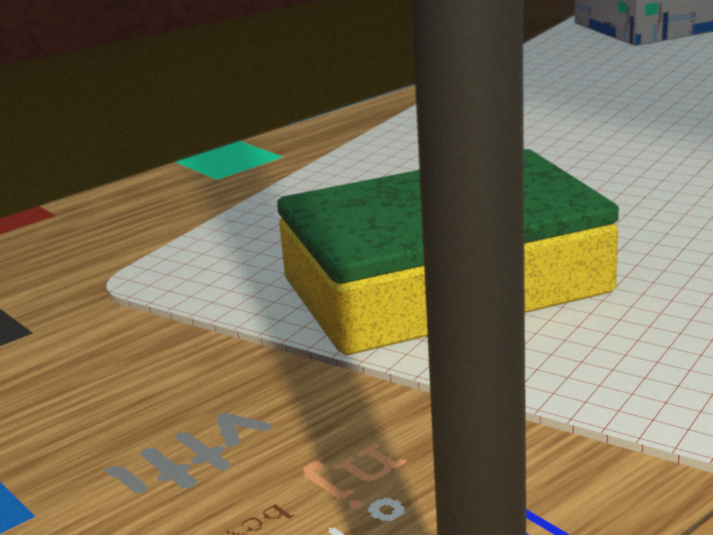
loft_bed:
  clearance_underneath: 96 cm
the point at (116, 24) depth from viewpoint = 391.2 cm
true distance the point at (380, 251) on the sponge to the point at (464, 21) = 19.1 cm
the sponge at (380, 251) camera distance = 33.4 cm
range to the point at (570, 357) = 33.2 cm
